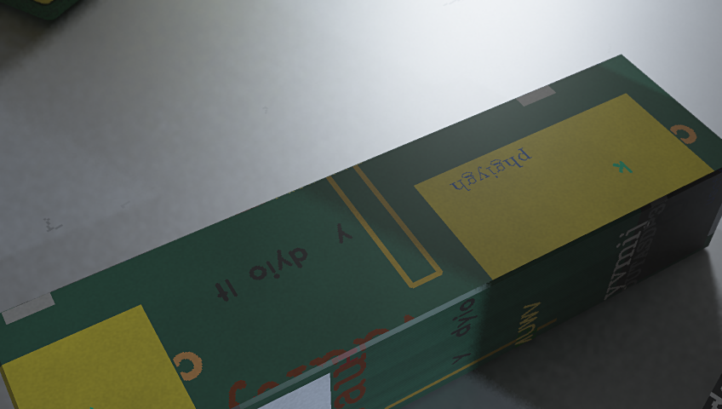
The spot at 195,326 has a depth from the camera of 198 mm.
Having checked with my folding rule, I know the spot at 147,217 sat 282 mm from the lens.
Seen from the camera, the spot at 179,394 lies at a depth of 201 mm.
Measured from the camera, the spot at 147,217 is 282 mm away.
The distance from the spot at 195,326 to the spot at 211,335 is 4 mm.
